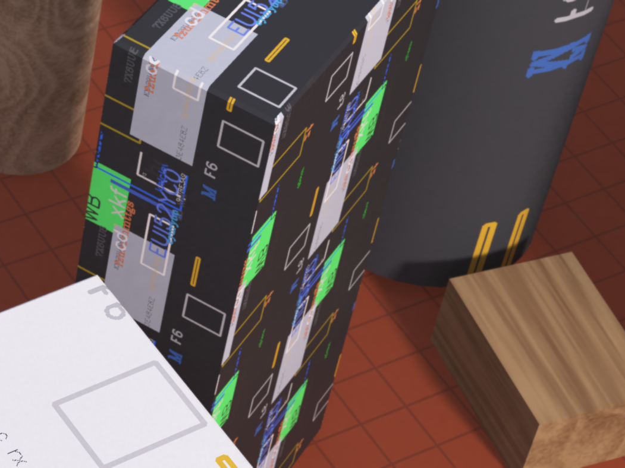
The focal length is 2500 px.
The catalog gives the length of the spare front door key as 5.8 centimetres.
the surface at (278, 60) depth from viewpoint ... 50.5 centimetres
